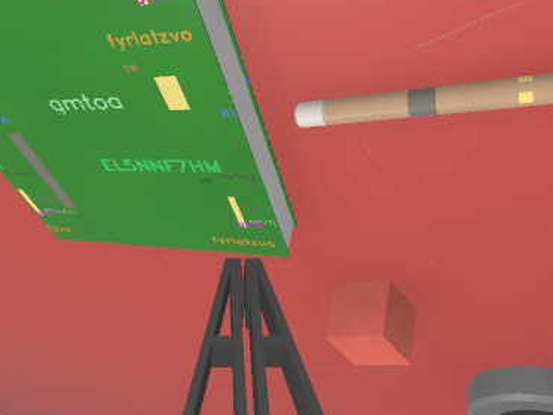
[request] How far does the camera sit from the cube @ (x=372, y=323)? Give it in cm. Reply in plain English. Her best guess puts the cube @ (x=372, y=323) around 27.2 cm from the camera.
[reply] Depth: 31 cm.
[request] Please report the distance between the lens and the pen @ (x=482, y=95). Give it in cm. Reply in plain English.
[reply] Estimated at 19.9 cm.
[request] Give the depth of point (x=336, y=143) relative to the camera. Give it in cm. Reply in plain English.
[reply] Roughly 24.4 cm.
